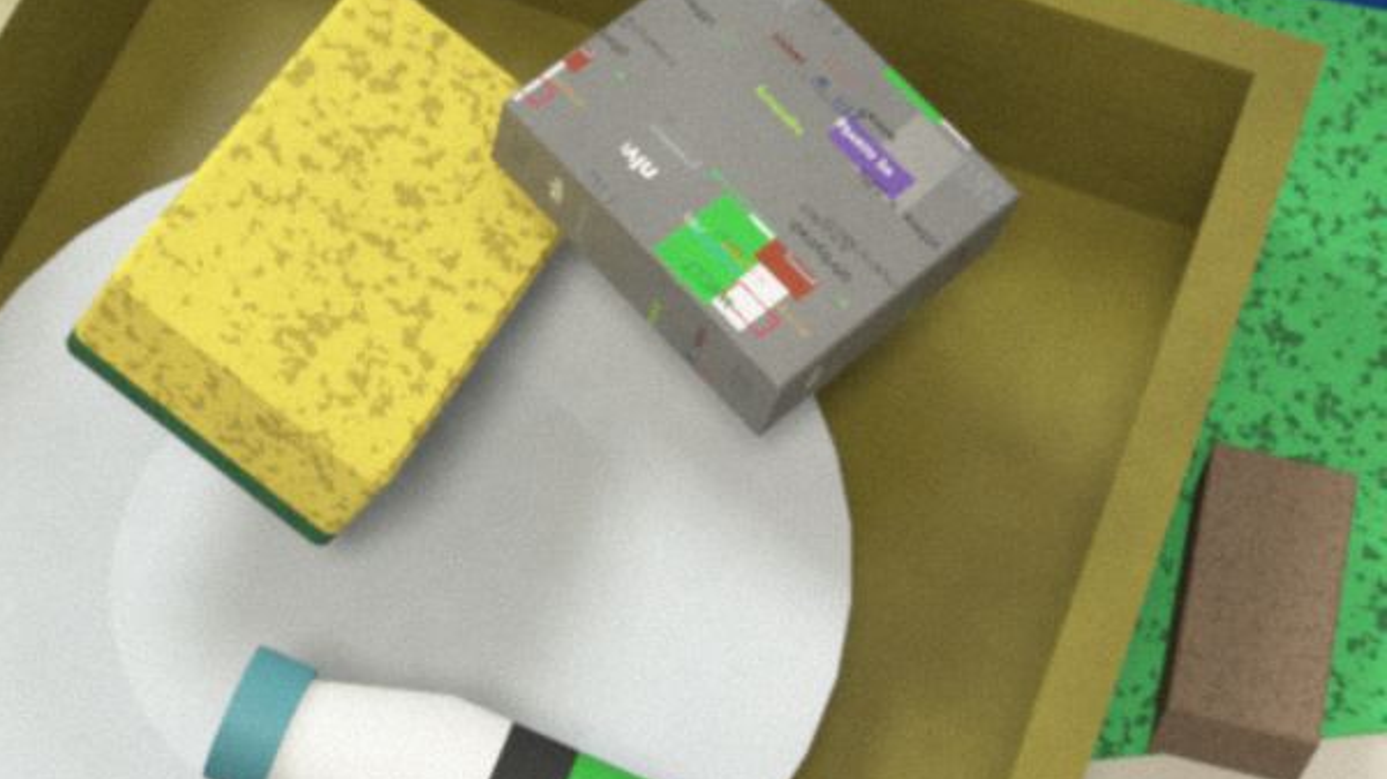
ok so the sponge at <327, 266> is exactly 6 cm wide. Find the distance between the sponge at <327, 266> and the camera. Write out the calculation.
Real span ≈ 6.0 cm (from the question)
Endpoints: (213, 154), (475, 360)
Span in the image = √((475 - 213)² + (360 - 154)²) = 333 px
Focal length ≈ 3110 px
Depth = focal length · real span / span in the image = 3110 · 6.0 / 333 = 56.0 cm
